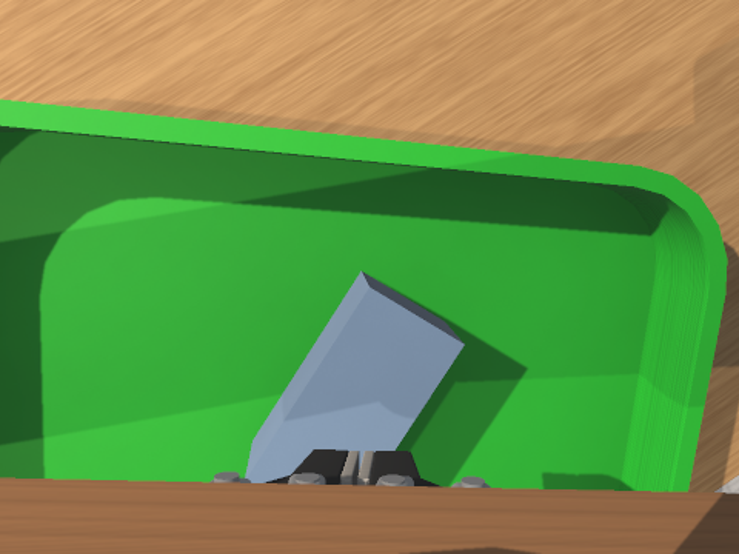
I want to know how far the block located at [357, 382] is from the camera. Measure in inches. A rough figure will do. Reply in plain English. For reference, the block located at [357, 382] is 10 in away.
Along the camera's viewing axis, the block located at [357, 382] is 10 in out.

